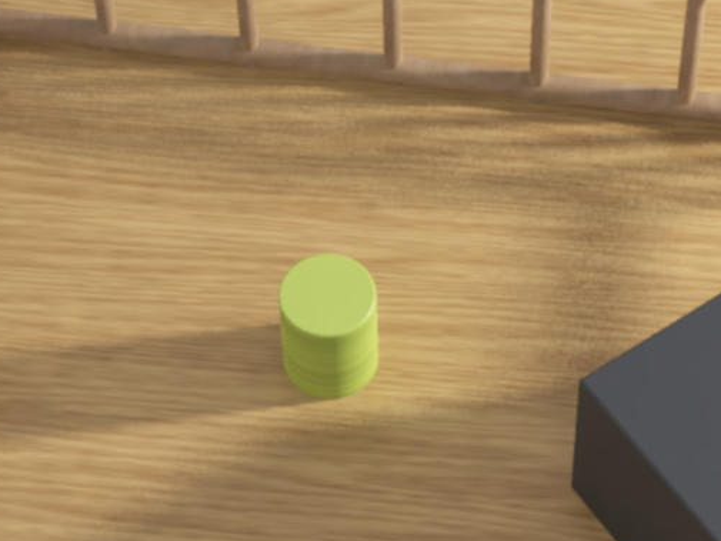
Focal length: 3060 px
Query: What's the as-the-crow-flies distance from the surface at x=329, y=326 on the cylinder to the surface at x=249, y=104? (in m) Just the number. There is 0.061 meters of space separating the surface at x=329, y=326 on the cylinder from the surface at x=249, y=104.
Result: 0.061
